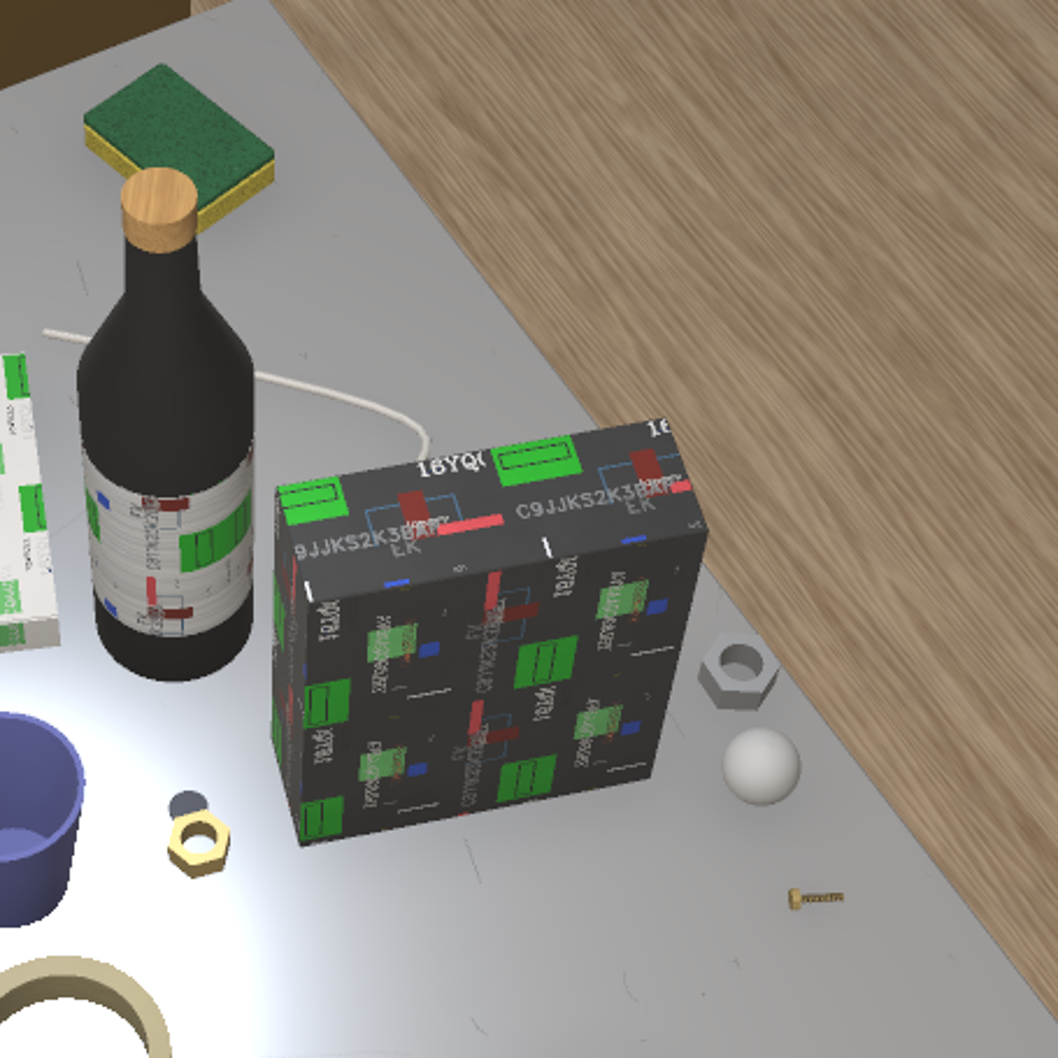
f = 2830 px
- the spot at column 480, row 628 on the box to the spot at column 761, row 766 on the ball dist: 18.6 centimetres
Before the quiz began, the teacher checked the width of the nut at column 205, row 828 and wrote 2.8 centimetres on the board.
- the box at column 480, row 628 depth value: 120.1 centimetres
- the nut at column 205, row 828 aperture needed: 2.8 centimetres
